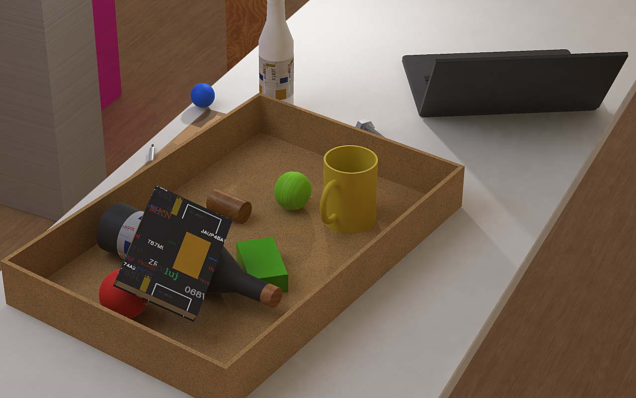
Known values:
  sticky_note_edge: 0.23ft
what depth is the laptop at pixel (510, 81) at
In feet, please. 7.8ft.
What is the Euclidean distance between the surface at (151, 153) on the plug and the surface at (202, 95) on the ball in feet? roughly 0.6ft
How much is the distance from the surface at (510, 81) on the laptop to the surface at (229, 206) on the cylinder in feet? Straight line: 1.8ft.
